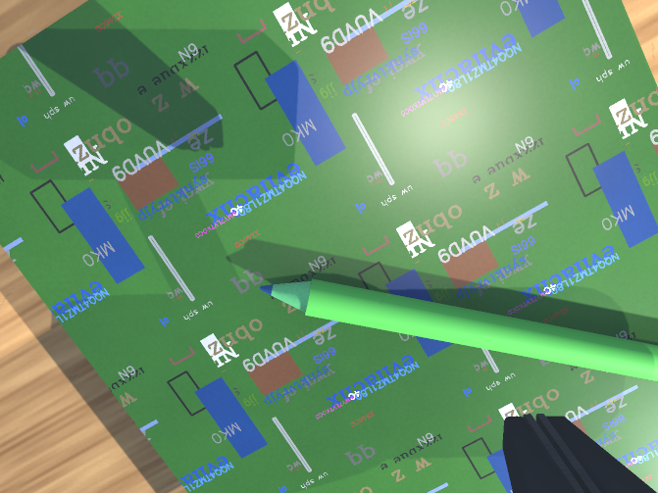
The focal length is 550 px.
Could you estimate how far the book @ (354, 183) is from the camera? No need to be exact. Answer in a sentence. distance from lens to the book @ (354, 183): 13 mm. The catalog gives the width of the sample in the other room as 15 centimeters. About 13 centimeters, going by the photo. Is 13 mm a typo?
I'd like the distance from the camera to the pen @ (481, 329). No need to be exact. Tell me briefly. 13 centimeters or so.
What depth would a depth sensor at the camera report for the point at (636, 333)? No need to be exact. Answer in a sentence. It's 14 centimeters away.
